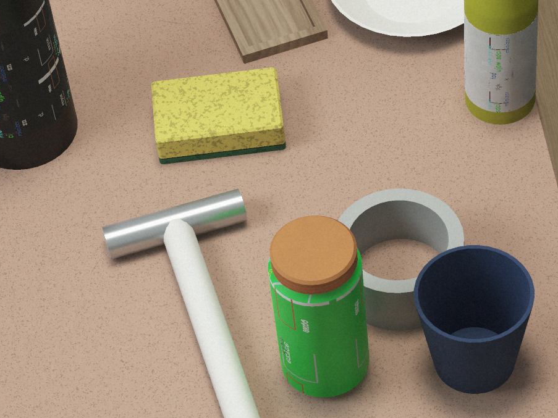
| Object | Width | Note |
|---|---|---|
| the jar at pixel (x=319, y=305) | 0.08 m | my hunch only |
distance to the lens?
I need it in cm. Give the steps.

Physical span ~ 6.4 cm
Edge pixels: (273, 310), (365, 302)
Span in pixels = sqrt((365 - 273)**2 + (310 - 302)**2) = 92 px
Focal length ~ 2040 px
Distance = focal length * physical span / span in pixels = 2040 * 6.4 / 92 = 141.9 cm
